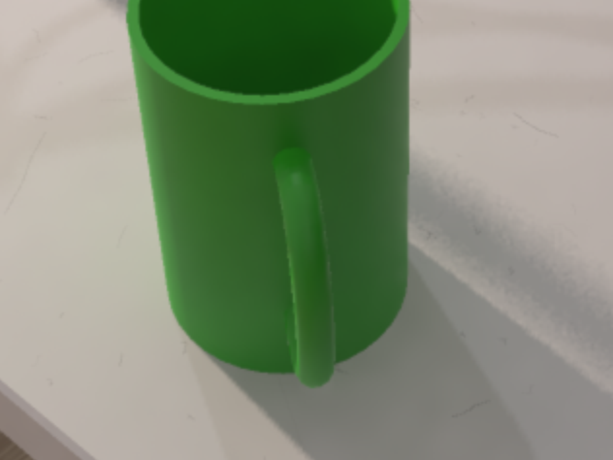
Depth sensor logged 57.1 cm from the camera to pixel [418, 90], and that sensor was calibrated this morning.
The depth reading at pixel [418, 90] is 57.1 cm.
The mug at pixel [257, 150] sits 42.6 cm from the camera.
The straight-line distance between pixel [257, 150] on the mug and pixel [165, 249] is 7.1 cm.
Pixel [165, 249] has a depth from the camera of 48.6 cm.
